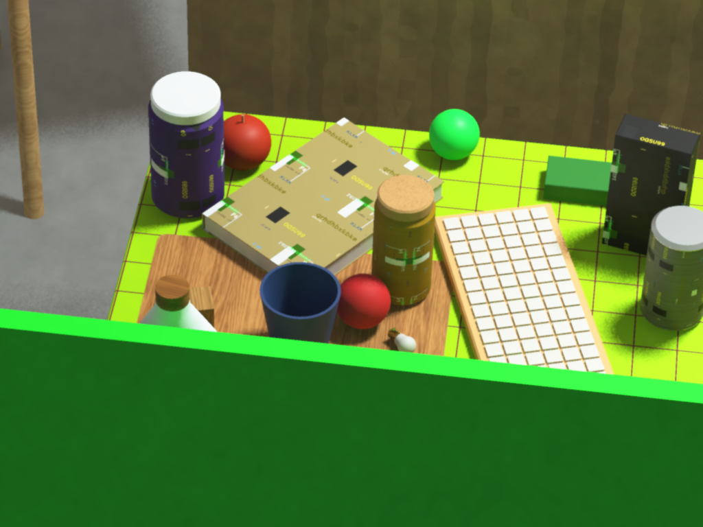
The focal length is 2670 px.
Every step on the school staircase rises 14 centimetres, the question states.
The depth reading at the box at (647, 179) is 276 centimetres.
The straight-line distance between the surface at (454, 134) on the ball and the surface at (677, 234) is 33 centimetres.
